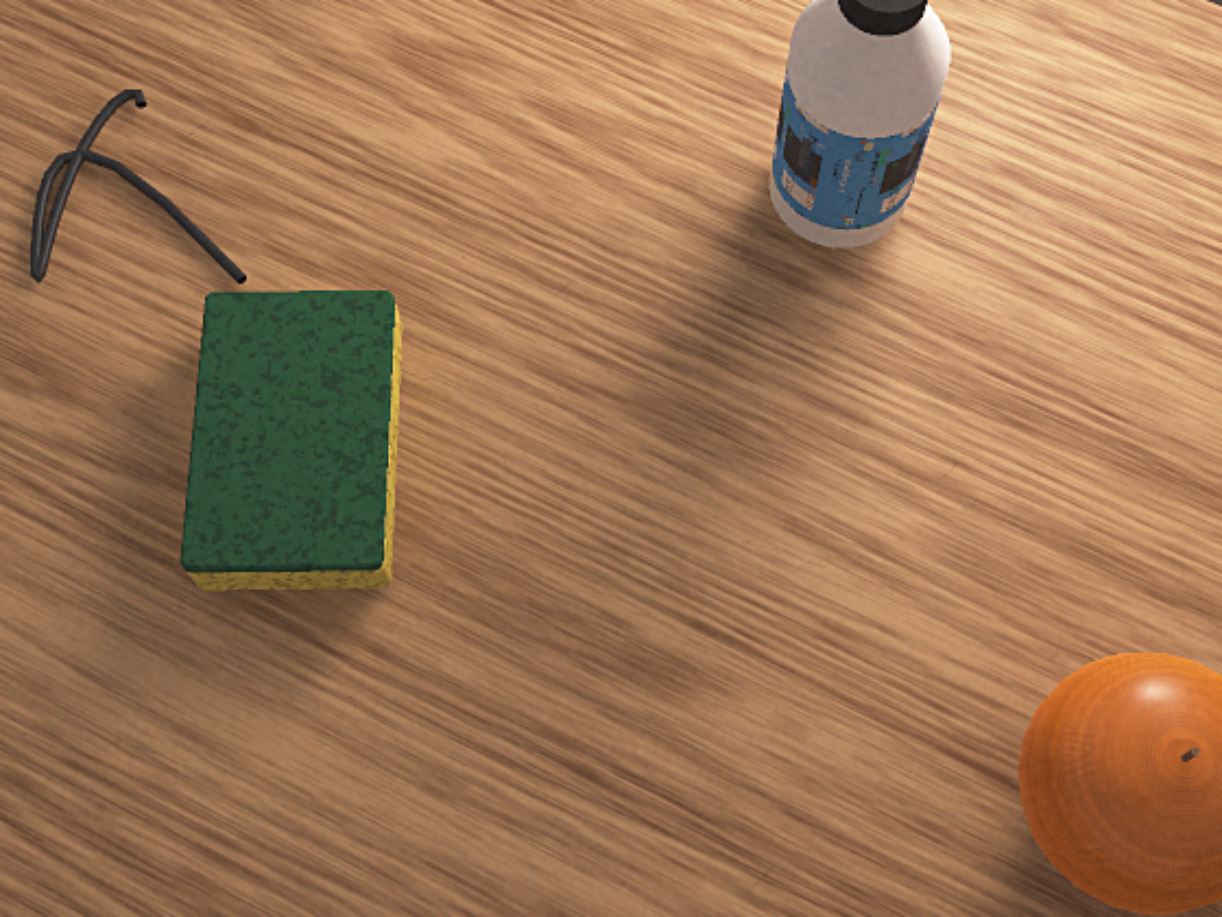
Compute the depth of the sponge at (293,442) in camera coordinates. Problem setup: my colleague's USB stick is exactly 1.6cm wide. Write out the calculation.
Actual span ≈ 7.3 cm
Edges: (193, 435), (396, 444)
Span in pixels = sqrt((396 - 193)^2 + (444 - 435)^2) = 203 px
Focal length ≈ 1680 px
Depth = focal length * actual span / span in pixels = 1680 * 7.3 / 203 = 60.4 cm
